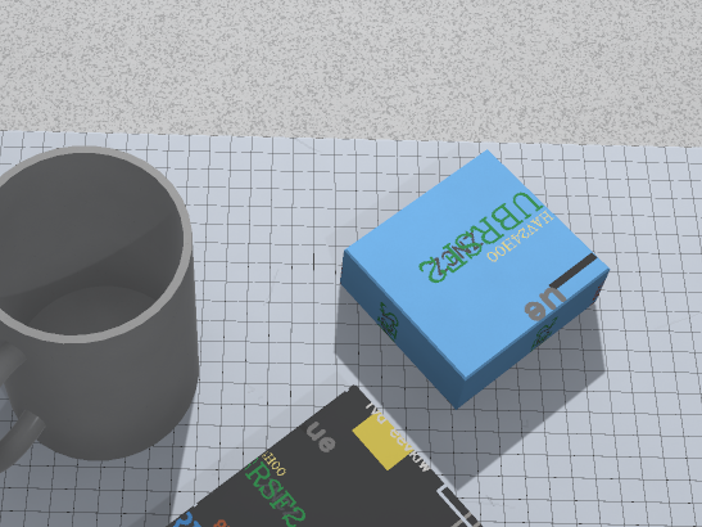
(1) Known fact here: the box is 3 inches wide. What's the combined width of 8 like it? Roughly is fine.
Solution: Going by the figure you gave, it's 24 inches.
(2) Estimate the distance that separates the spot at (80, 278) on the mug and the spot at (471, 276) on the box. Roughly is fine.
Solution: From the spot at (80, 278) on the mug to the spot at (471, 276) on the box it is 6 inches.
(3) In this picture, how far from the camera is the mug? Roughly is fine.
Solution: The mug is at a depth of 22 inches.
